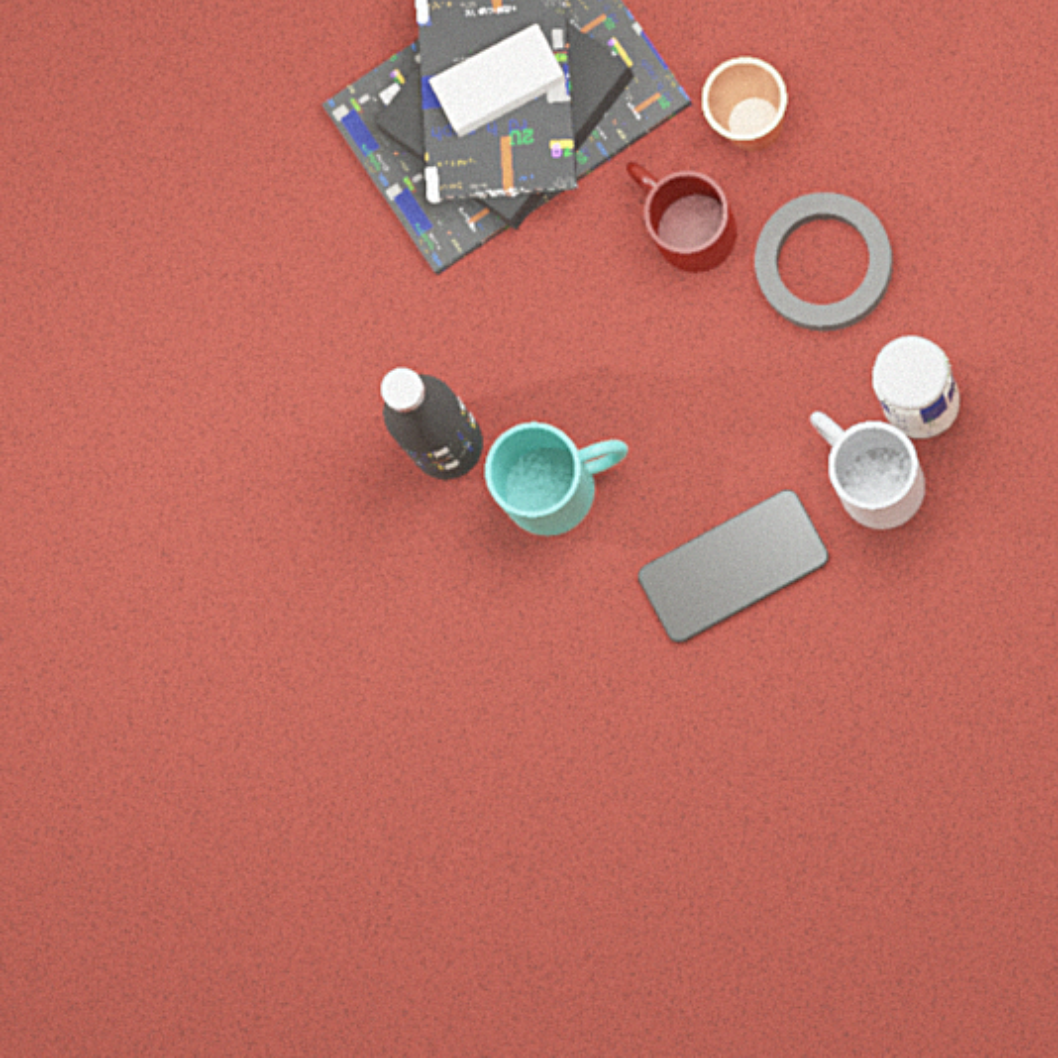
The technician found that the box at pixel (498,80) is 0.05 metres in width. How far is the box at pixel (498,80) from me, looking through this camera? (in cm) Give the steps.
Real span = 5.0 cm (from the question)
Edge pixels: (484, 54), (512, 108)
Span in the image = √((512 − 484)² + (108 − 54)²) = 61 px
Focal length ≈ 5780 px
Distance from the camera = focal length × real span / span in the image = 5780 × 5.0 / 61 = 473.8 cm
